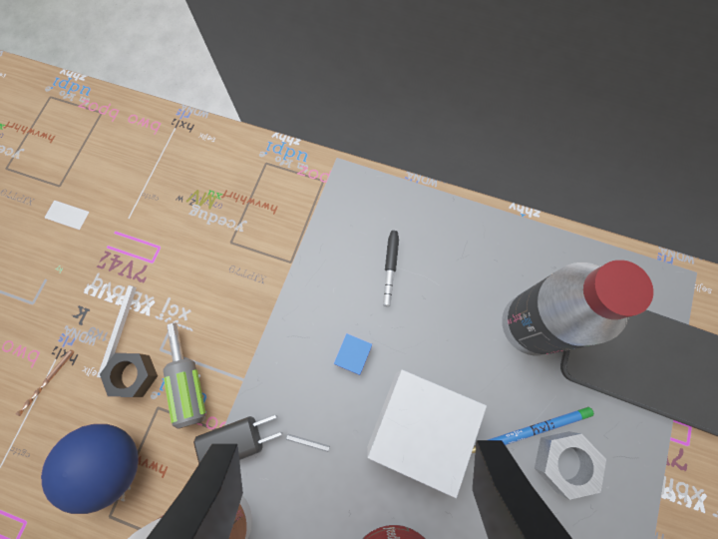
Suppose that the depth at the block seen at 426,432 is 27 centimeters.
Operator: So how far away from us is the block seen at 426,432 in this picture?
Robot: Seen from the camera, the block seen at 426,432 lies at a depth of 27 centimeters.
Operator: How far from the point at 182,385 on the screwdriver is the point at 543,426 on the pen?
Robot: The Euclidean distance from the point at 543,426 on the pen to the point at 182,385 on the screwdriver measures 26.3 centimeters.
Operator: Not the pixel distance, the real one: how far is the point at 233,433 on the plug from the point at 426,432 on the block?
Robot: The direct distance between the point at 233,433 on the plug and the point at 426,432 on the block works out to 13.7 centimeters.
